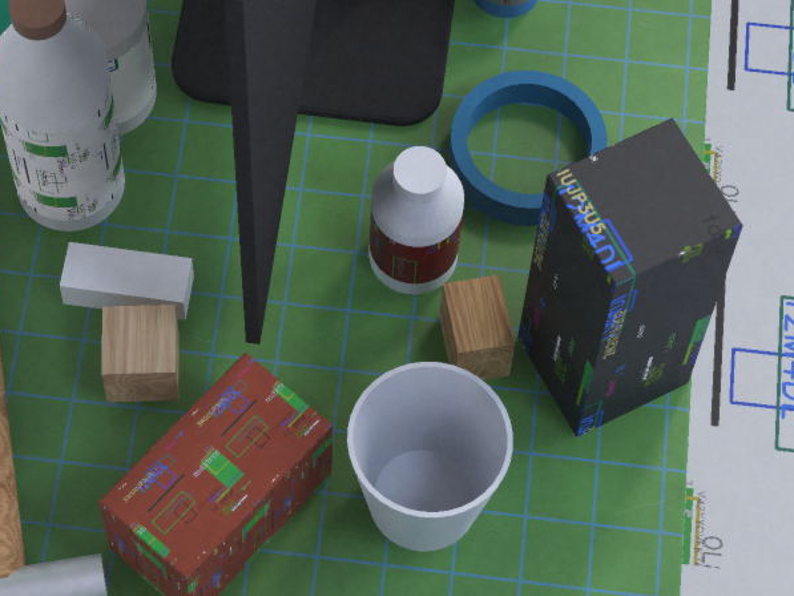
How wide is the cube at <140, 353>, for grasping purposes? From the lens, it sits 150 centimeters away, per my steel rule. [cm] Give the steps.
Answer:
Distance from the camera: about 150.0 cm (as stated)
Opposite edges: (103, 353), (178, 353)
Apparent span = 178 - 103 = 75 px
Focal length: about 2440 px
Actual span = distance from the camera * apparent span / focal length = 150.0 * 75 / 2440 = 4.6 cm
